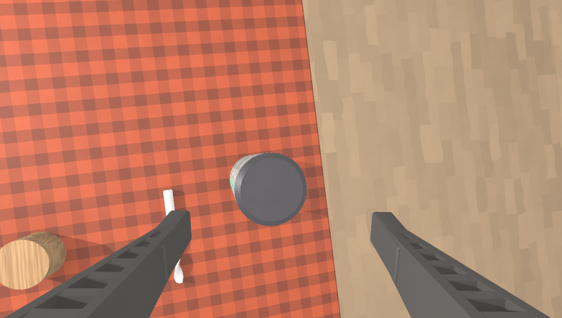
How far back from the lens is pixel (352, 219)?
roughly 106.2 cm

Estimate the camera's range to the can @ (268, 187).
roughly 22.4 cm

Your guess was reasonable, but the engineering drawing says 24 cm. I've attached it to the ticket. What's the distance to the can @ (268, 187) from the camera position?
24 cm

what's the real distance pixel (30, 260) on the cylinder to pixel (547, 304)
roughly 173.2 cm

